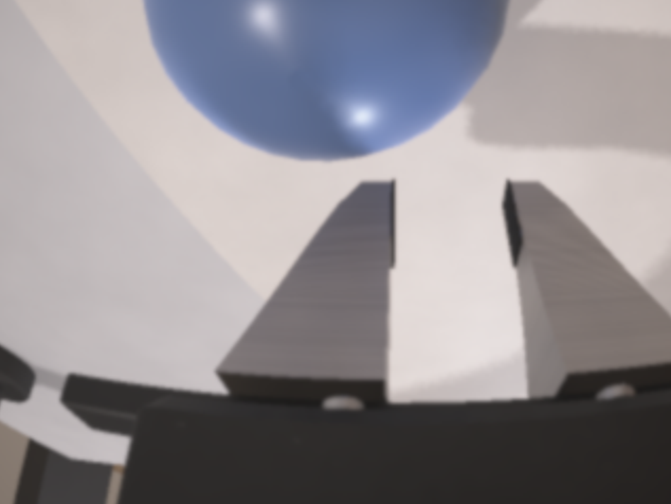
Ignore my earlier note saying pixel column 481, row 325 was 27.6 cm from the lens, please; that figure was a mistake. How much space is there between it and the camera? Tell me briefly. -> Somewhere near 24.7 cm.
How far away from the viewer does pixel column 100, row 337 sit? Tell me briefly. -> Looks like 29.7 cm.
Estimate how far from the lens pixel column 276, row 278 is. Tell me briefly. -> Maybe 22.4 cm.
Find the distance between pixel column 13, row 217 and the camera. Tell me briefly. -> It's 21.1 cm away.
